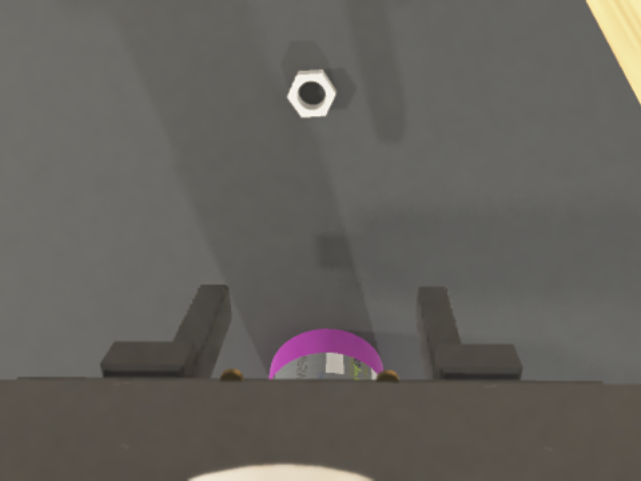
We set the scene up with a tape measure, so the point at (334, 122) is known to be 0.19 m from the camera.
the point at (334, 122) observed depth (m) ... 0.19
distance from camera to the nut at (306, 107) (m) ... 0.18
